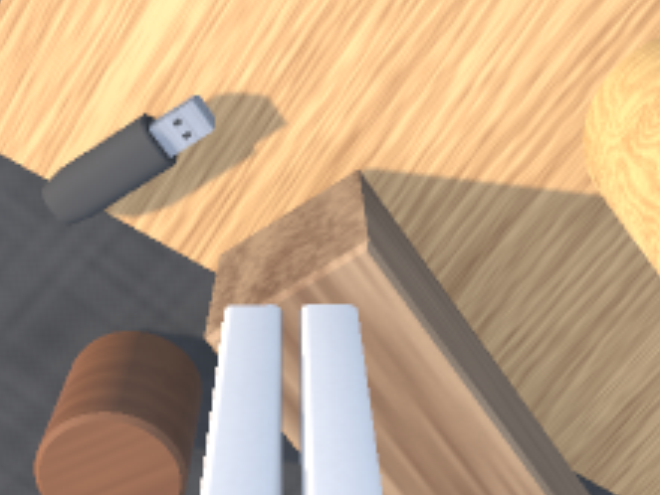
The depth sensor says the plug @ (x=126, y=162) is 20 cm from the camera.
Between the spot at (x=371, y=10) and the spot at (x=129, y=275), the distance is 9 cm.
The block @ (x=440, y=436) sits 20 cm from the camera.
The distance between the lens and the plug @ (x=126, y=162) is 20 cm.
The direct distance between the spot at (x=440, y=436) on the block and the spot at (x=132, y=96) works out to 10 cm.
